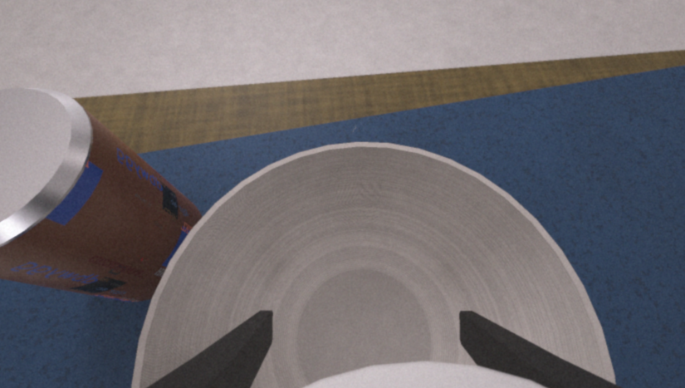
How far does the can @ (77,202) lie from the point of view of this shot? 11.4 cm.
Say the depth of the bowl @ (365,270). 19.5 cm.
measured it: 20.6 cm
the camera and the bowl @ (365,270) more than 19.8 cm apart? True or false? True.
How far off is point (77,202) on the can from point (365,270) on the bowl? 15.3 cm.
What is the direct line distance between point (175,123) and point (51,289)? 15 cm.
